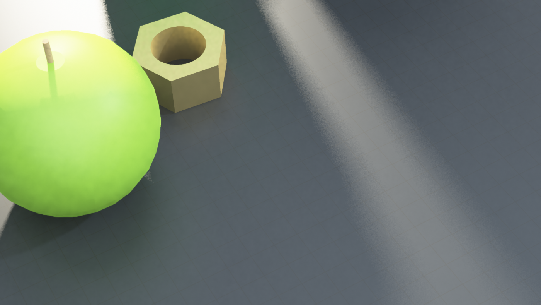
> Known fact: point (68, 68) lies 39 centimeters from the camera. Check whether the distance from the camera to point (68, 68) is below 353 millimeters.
nope
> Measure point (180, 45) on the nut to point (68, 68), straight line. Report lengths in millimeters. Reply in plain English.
Going straight from point (180, 45) on the nut to point (68, 68) covers 100 millimeters.
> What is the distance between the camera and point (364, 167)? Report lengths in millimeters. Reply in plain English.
The depth of point (364, 167) is 445 millimeters.
